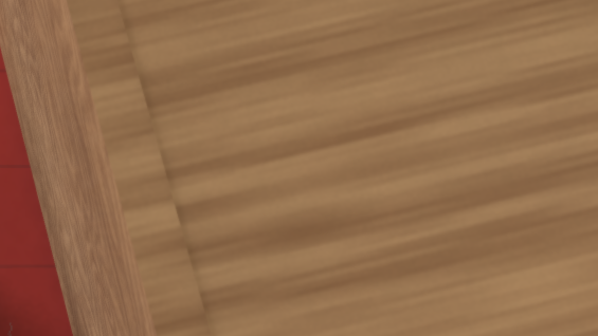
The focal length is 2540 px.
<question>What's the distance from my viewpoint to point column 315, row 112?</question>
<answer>36.7 centimetres</answer>
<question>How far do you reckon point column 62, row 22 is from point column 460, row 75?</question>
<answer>6.6 centimetres</answer>
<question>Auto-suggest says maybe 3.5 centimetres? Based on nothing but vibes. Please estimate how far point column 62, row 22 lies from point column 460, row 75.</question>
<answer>6.6 centimetres</answer>
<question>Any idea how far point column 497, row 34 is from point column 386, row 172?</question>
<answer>2.8 centimetres</answer>
